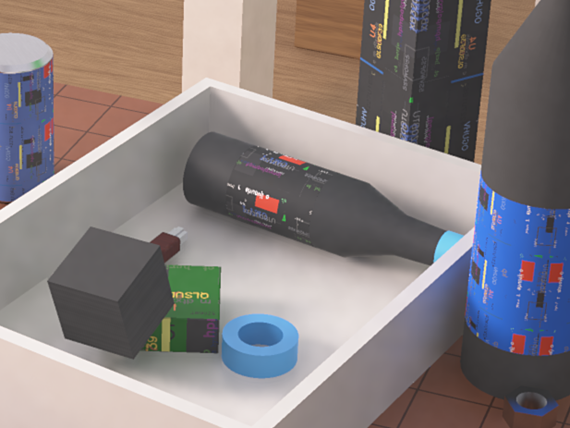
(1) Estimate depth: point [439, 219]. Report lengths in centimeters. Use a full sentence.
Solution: Point [439, 219] has a depth from the camera of 162 cm.
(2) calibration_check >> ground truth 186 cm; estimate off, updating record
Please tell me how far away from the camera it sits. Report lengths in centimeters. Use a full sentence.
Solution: The distance between the lens and point [439, 219] is 186 cm.
